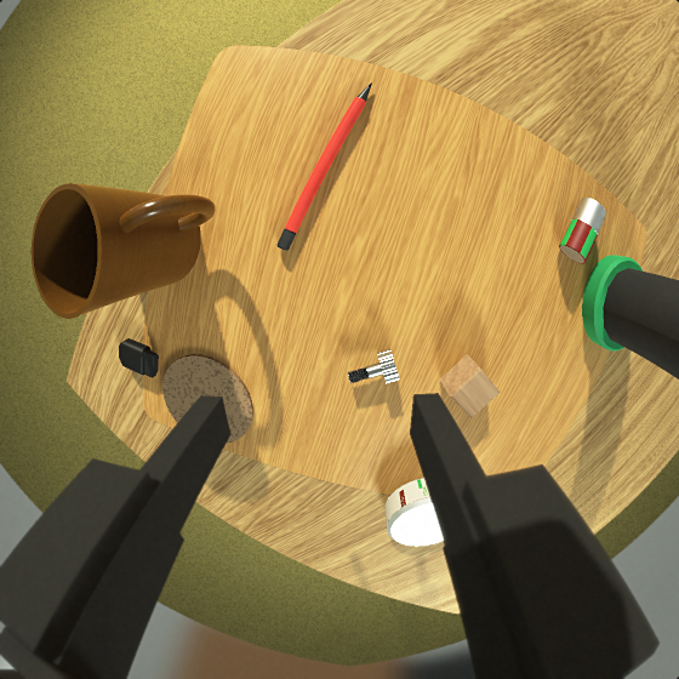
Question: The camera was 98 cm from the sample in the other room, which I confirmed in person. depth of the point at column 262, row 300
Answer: 21.6 cm.

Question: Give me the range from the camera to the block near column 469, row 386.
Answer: 19.9 cm.

